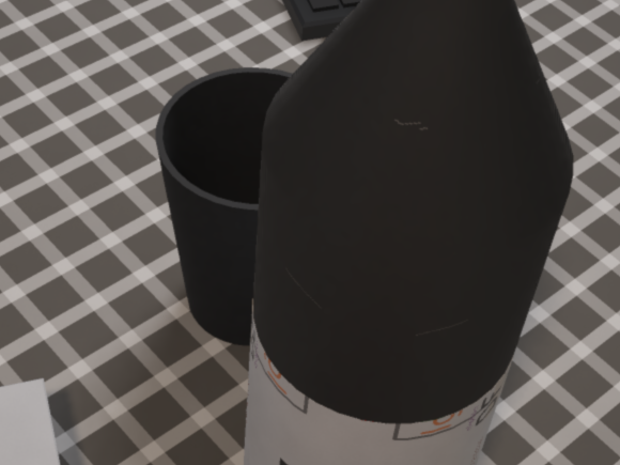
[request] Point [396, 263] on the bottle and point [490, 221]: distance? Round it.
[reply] 3 centimeters
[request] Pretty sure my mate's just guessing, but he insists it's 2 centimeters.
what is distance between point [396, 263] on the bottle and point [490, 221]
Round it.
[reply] 3 centimeters
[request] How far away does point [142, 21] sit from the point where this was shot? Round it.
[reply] 73 centimeters
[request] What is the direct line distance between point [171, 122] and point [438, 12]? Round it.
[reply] 25 centimeters
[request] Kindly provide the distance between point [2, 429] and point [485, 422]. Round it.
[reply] 20 centimeters
